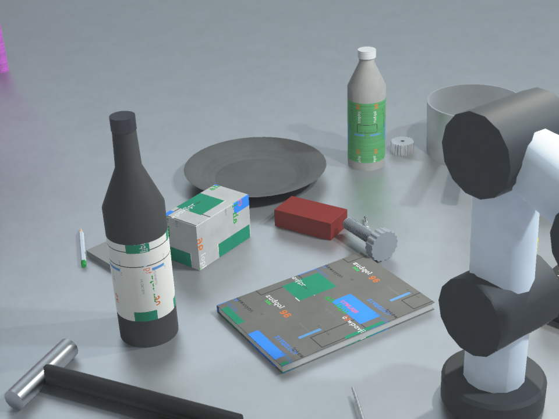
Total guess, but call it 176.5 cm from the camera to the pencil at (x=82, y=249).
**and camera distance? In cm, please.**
Depth: 139.1 centimeters.

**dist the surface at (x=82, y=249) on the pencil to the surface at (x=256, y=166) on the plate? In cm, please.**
Just about 38 centimeters.

